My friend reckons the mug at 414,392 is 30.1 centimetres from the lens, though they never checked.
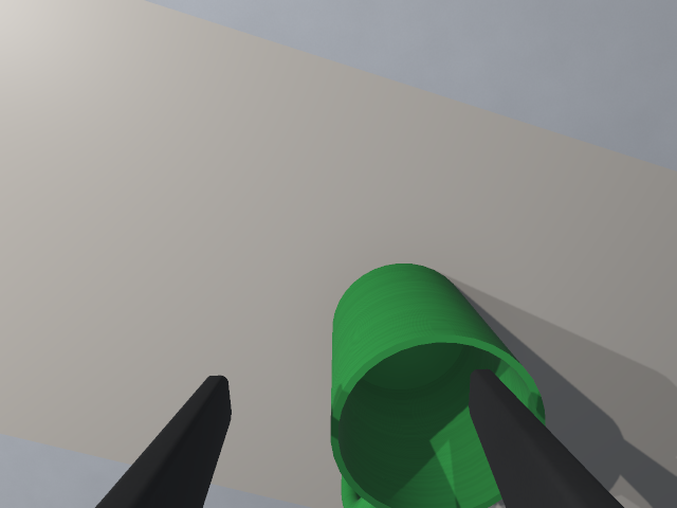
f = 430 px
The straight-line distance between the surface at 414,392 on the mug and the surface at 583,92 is 19.2 centimetres.
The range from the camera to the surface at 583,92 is 22.7 centimetres.
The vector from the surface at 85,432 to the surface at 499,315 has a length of 27.2 centimetres.
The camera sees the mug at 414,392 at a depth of 26 centimetres.
